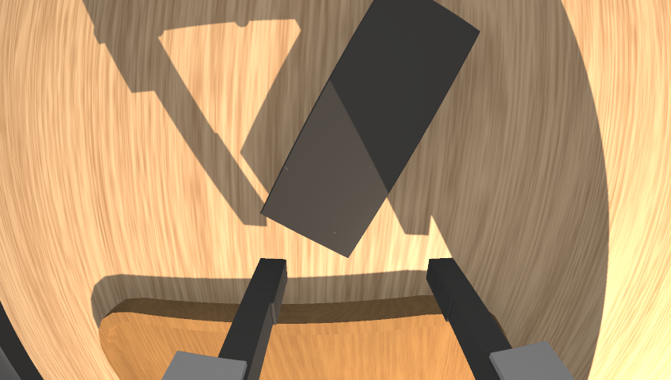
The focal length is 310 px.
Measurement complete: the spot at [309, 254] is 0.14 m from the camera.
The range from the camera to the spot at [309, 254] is 0.14 m.
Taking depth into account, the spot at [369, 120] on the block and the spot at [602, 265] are 0.178 m apart.
